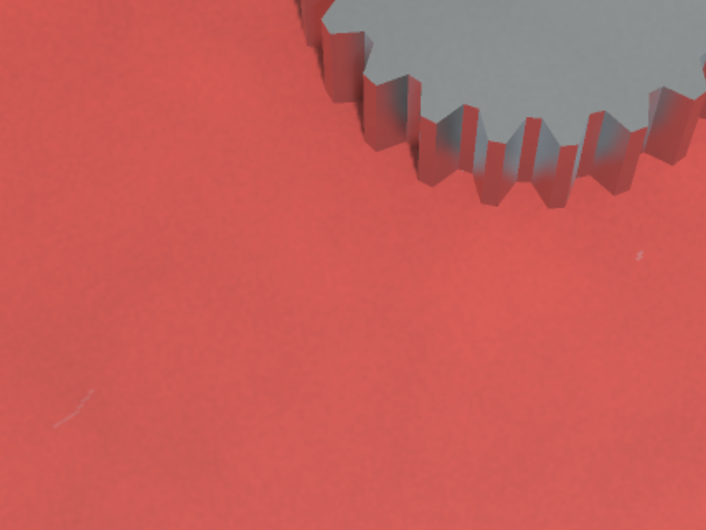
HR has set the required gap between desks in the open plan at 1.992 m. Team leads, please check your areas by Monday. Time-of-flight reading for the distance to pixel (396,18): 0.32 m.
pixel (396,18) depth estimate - 0.32 m
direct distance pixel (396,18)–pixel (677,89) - 0.032 m
